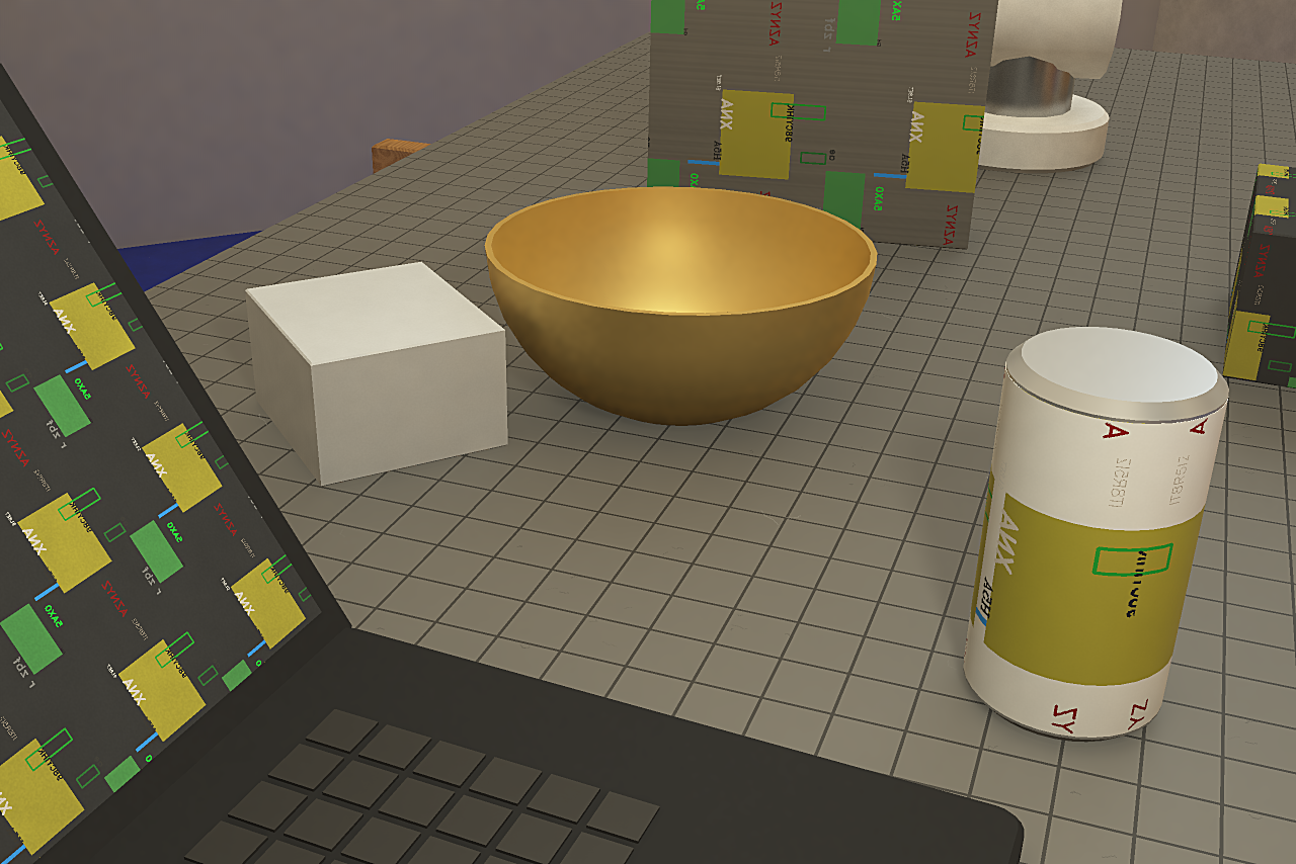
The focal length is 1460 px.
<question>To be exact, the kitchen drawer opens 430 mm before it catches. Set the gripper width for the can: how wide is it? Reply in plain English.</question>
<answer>Width-wise, the can comes in at 64 mm.</answer>
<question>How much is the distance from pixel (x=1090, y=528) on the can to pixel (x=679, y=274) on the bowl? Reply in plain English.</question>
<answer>As the crow flies, pixel (x=1090, y=528) on the can to pixel (x=679, y=274) on the bowl is 368 mm.</answer>
